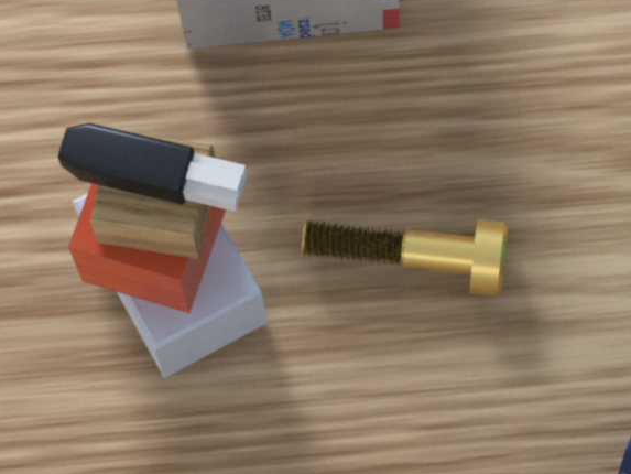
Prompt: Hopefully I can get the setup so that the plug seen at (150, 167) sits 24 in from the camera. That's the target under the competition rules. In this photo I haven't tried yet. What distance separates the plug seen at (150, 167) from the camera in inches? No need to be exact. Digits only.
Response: 29

